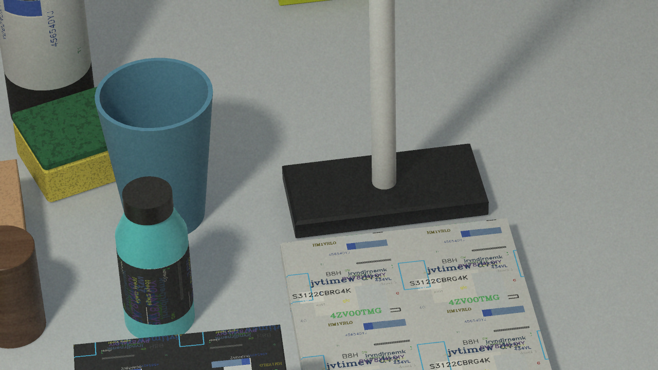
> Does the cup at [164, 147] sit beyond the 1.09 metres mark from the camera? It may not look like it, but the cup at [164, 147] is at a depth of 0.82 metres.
No
